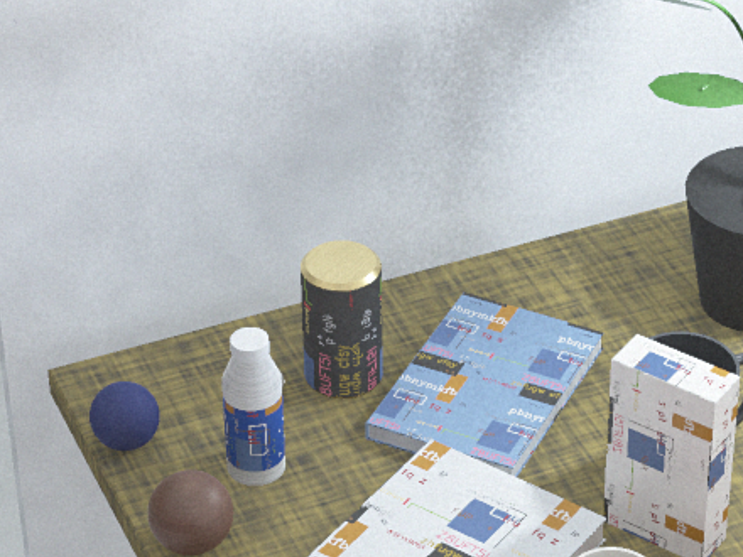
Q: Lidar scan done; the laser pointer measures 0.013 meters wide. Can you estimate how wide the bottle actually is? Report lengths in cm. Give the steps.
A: Distance from the camera ≈ 229.4 cm
Edges: (223, 408), (280, 405)
Size in the image = √((280 − 223)² + (408 − 405)²) = 57 px
Focal length ≈ 2900 px
Real size = distance from the camera × size in the image ÷ focal length = 229.4 × 57 ÷ 2900 = 4.5 cm
